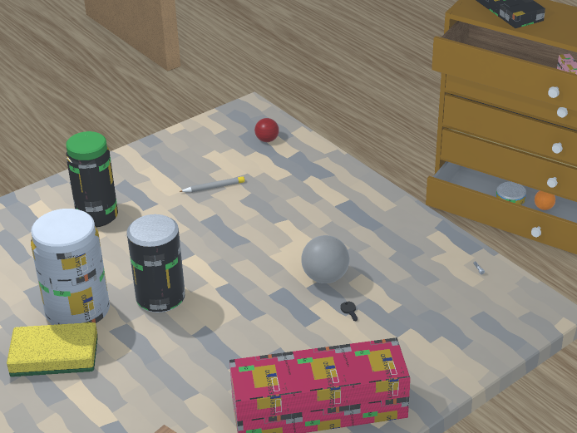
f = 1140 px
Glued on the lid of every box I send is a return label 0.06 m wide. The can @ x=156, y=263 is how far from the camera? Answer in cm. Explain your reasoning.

True size ≈ 6.5 cm
Endpoints: (131, 266), (181, 260)
Size in pixels = sqrt((181 - 131)^2 + (266 - 260)^2) = 50 px
Distance = focal length * true size / size in pixels = 1140 * 6.5 / 50 = 148.2 cm
